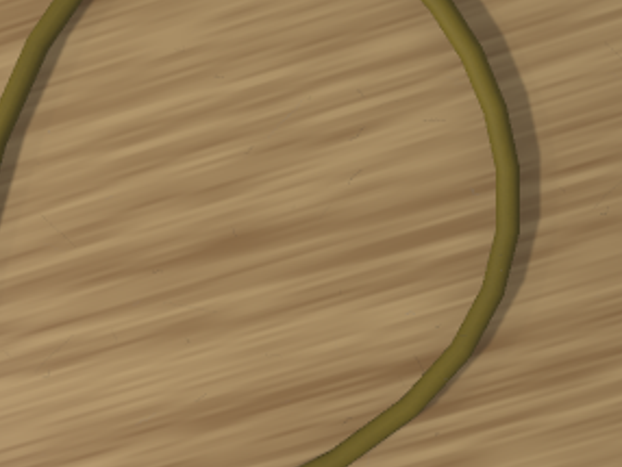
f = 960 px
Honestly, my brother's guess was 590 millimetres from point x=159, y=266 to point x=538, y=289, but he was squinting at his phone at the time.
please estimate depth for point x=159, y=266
257 millimetres
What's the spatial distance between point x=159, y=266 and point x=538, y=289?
100 millimetres
